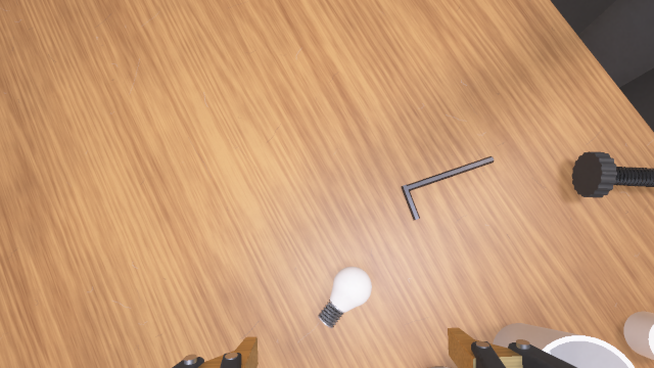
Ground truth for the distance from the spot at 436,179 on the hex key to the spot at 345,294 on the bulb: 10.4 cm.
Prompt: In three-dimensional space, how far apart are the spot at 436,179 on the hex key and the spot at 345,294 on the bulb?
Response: It comes to 10.4 cm.

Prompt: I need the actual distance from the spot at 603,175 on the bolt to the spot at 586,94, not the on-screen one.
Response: Straight line: 7.5 cm.

